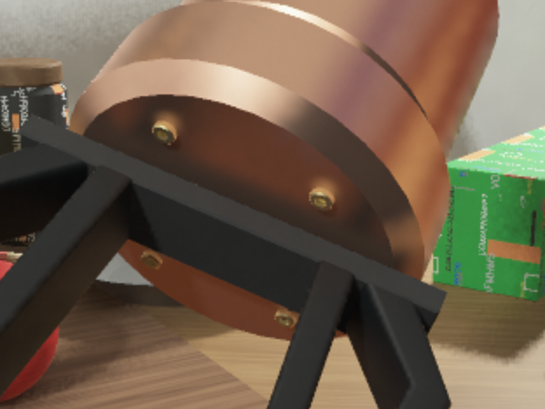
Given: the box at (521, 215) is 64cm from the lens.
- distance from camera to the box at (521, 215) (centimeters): 64
